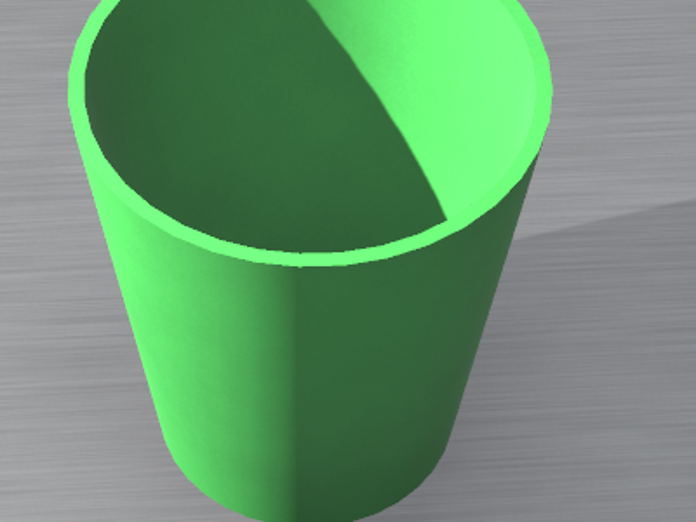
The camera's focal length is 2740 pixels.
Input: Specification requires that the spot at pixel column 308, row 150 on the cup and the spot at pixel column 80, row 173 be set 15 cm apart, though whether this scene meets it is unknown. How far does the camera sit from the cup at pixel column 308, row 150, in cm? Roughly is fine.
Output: It's about 57 cm away.
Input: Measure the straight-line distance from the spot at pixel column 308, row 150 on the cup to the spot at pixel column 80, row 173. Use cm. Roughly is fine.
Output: Close to 8 cm.
